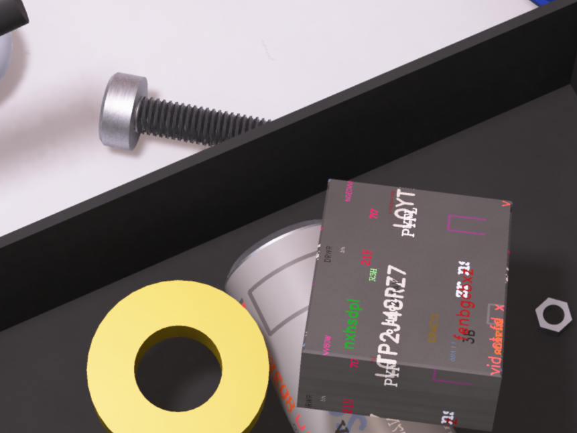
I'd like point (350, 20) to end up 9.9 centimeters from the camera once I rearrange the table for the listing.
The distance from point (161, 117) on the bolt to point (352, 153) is 7.9 centimeters.
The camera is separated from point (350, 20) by 88.9 centimeters.
